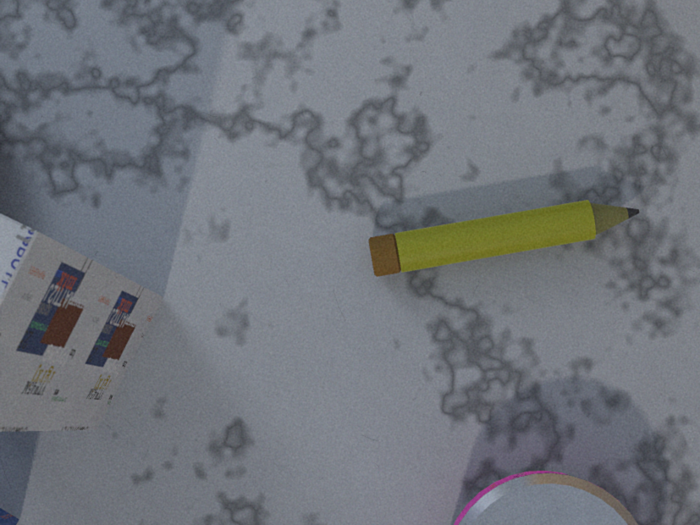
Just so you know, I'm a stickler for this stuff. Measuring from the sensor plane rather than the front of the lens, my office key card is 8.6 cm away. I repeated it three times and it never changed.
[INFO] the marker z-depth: 54.4 cm.
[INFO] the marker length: 11.8 cm.
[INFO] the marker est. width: 1.7 cm.
